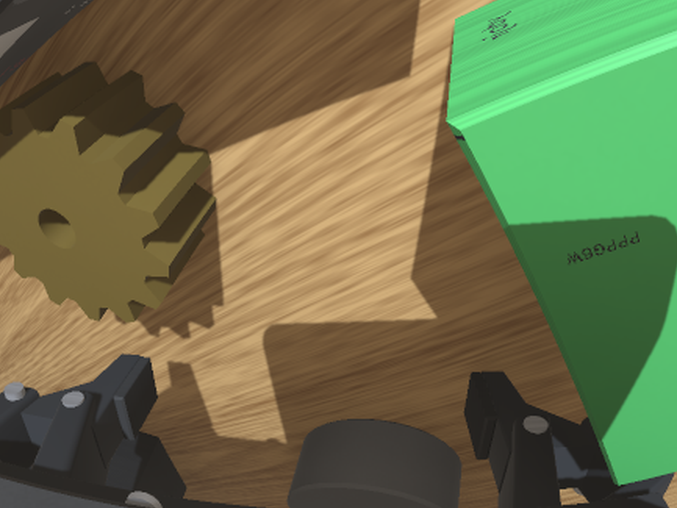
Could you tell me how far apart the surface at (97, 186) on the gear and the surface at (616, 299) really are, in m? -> 0.07 meters.
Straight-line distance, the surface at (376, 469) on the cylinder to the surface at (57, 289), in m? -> 0.09 meters.
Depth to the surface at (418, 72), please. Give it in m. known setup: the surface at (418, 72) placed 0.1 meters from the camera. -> 0.1 meters.
